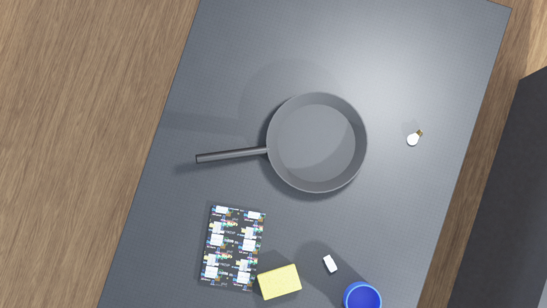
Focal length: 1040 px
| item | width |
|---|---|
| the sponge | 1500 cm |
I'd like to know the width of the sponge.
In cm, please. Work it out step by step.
1500 cm can't be right, so I'll go by the picture.
Distance from the camera ~ 242.5 cm
Endpoints: (275, 269), (283, 294)
Span in the image = sqrt((283 - 275)**2 + (294 - 269)**2) = 26 px
Actual span = distance from the camera * span in the image / focal length = 242.5 * 26 / 1040 = 6.1 cm
